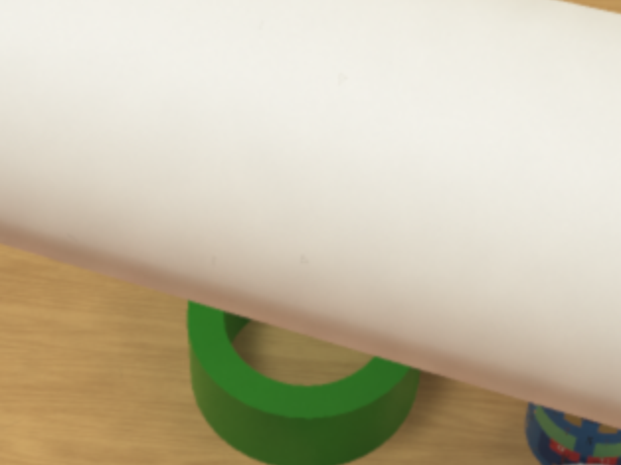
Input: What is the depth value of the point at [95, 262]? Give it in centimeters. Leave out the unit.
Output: 37.8
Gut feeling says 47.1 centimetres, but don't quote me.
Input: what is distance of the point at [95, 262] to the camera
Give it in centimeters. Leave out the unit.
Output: 37.8
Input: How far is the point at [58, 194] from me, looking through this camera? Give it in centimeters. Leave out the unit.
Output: 36.4
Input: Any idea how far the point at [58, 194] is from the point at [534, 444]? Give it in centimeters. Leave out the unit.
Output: 57.8
